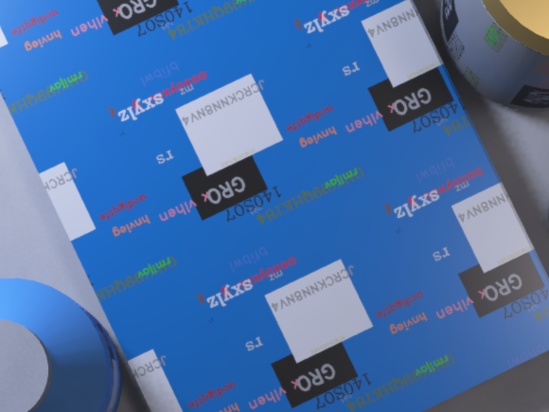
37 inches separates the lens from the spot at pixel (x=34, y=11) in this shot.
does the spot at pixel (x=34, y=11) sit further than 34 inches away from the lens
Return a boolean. true
